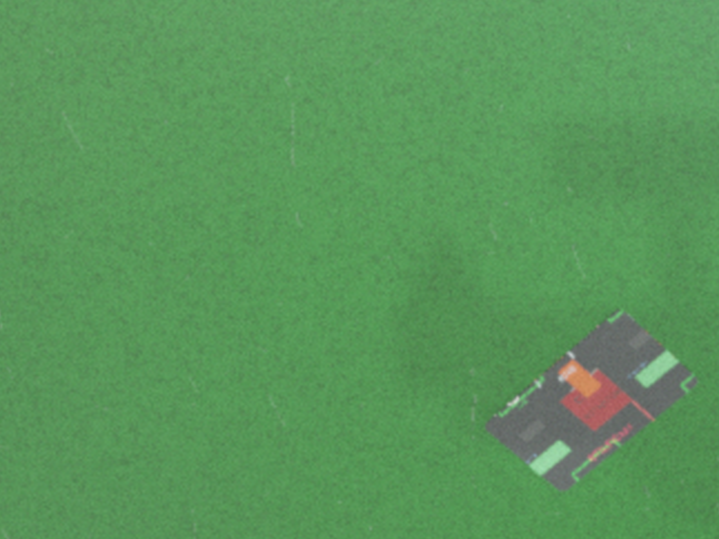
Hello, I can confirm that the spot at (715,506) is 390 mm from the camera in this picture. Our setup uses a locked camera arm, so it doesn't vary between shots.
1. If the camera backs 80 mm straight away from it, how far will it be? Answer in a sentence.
That would be 470 mm.
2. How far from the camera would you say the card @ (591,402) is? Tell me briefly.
Depth: 373 mm.
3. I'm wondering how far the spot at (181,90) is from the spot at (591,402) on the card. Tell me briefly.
193 mm
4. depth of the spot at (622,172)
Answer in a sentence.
It's 332 mm away.
